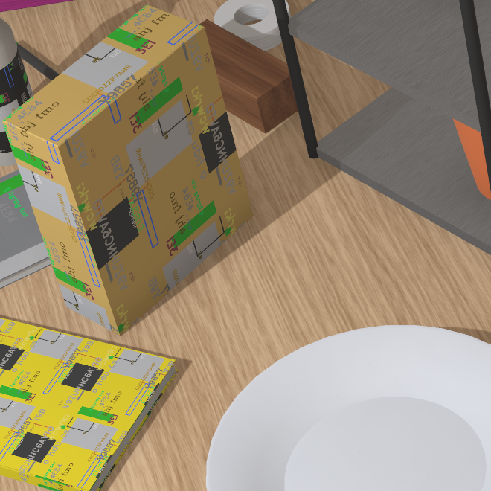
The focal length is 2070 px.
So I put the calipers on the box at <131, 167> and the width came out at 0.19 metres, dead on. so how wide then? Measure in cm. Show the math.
Real span: about 19.0 cm (your figure)
So the width is 19.0 cm.
